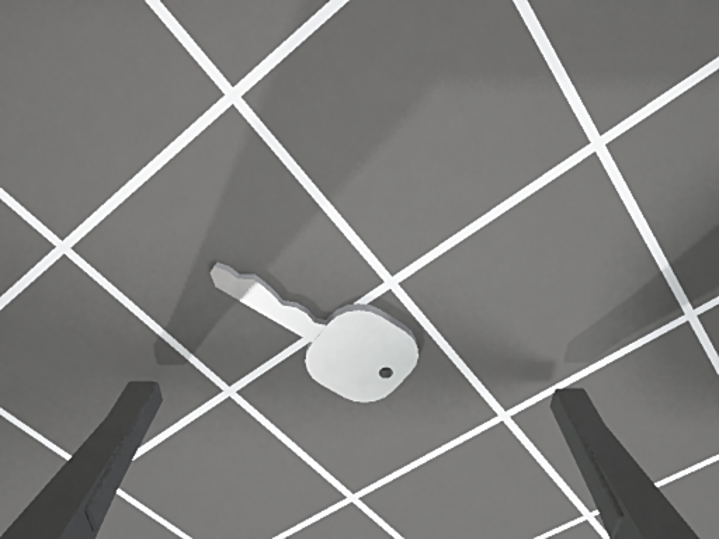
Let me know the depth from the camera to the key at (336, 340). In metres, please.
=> about 0.129 m
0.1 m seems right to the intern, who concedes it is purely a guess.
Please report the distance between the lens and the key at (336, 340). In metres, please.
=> about 0.129 m
